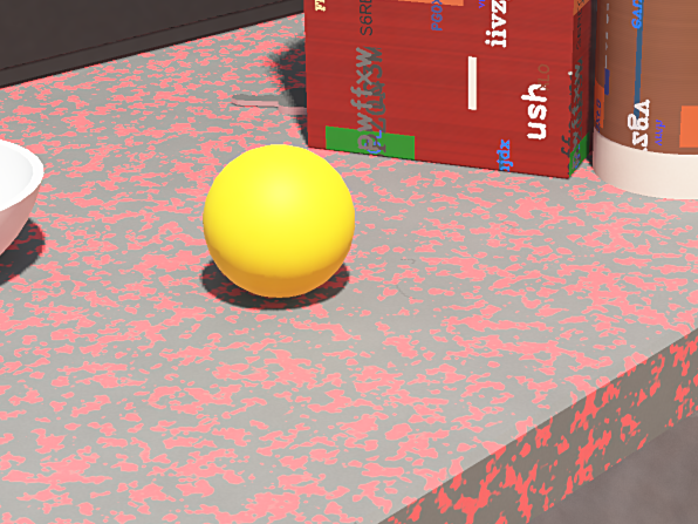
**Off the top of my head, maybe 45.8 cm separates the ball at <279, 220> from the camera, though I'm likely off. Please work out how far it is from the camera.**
51.6 cm

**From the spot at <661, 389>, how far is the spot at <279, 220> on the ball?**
11.2 cm

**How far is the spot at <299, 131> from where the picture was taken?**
66.9 cm

